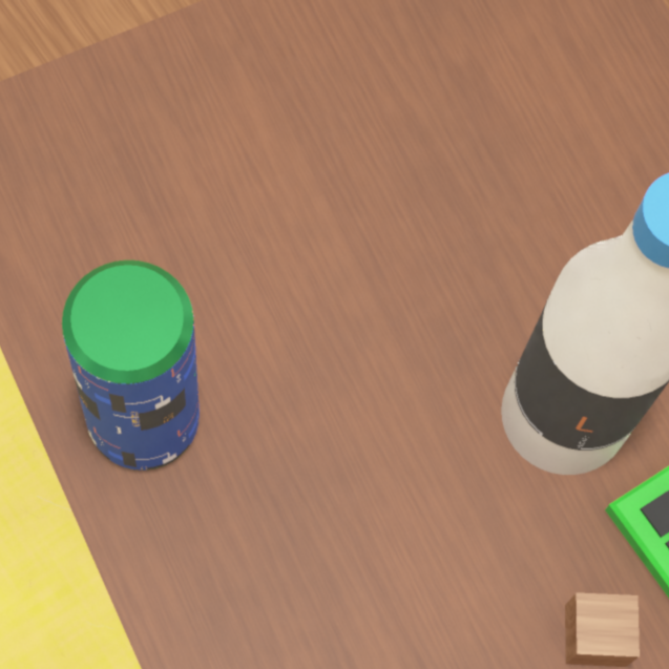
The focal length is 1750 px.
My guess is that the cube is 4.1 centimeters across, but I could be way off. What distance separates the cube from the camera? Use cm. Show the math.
True span ~ 3.1 cm
Endpoints: (565, 629), (638, 629)
Span in pixels = 638 - 565 = 73 px
Depth = focal length * true span / span in pixels = 1750 * 3.1 / 73 = 74.3 cm
